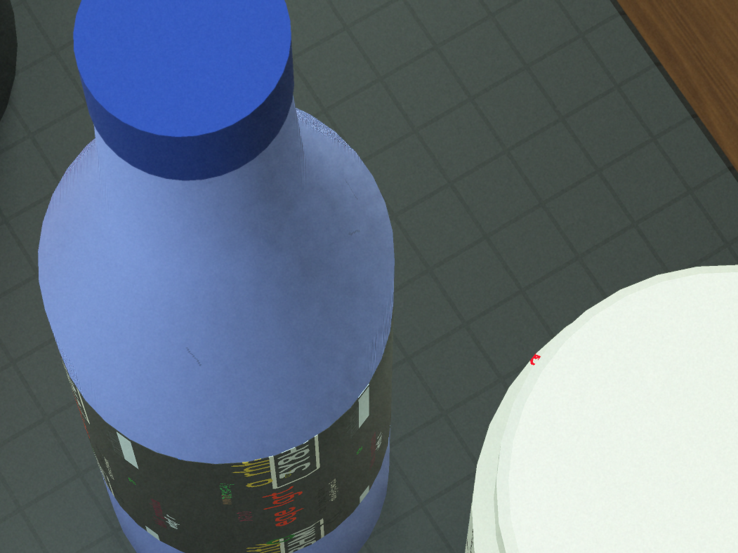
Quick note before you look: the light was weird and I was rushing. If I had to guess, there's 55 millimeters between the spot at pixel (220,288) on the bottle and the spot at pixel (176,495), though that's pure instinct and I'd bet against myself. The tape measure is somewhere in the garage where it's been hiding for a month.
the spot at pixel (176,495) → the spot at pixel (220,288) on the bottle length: 87 millimeters.
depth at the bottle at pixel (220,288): 445 millimeters.
